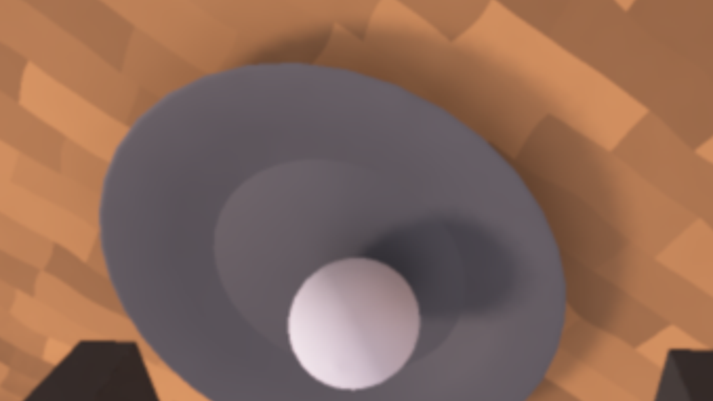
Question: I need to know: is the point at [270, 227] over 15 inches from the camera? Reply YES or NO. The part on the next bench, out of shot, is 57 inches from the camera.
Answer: NO

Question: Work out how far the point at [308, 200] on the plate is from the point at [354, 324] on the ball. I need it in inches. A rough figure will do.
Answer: 3

